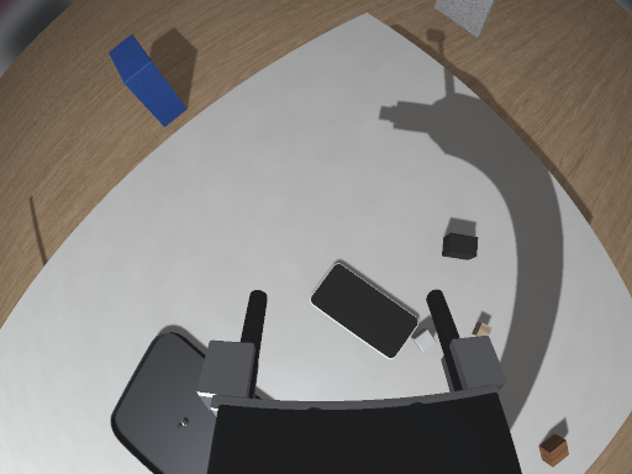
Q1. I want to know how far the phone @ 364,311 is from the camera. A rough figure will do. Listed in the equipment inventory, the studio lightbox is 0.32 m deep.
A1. Approximately 0.42 m

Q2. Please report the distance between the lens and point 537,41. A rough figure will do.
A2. Approximately 1.39 m

